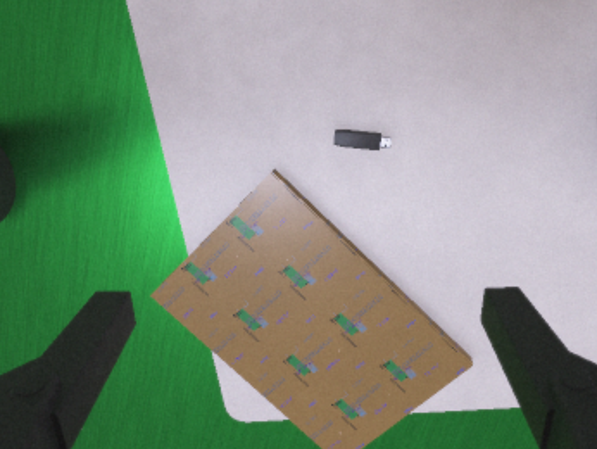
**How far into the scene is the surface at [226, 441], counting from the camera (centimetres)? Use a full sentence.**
The surface at [226, 441] has a depth from the camera of 46.1 cm.

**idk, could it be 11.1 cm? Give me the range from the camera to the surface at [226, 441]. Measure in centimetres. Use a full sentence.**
Relative to the camera, the surface at [226, 441] sits at a depth of 46.1 cm.

